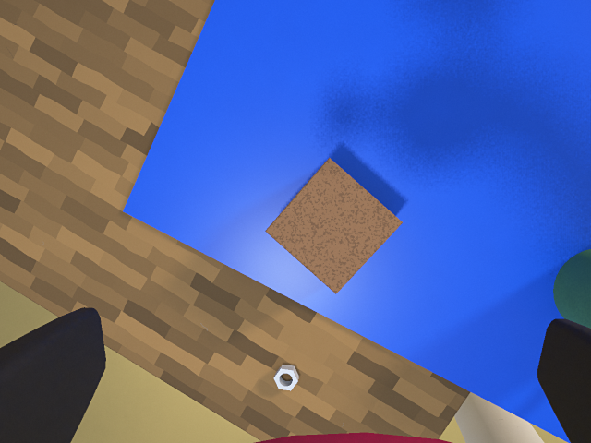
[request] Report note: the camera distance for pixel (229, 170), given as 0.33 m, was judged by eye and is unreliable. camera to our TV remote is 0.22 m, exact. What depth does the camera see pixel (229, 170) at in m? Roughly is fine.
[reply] around 0.41 m
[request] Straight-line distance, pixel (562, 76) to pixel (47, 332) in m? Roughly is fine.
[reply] around 0.41 m
